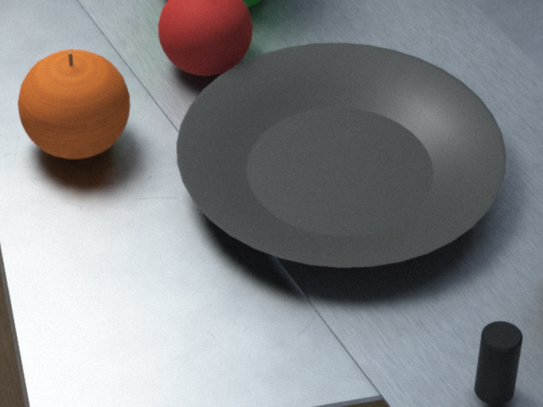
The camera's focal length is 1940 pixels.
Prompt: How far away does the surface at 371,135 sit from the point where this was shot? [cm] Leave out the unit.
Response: 130.7

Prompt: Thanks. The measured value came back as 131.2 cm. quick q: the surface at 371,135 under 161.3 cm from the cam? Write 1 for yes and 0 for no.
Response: 1

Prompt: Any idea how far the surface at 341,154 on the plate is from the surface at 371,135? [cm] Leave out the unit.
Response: 2.8

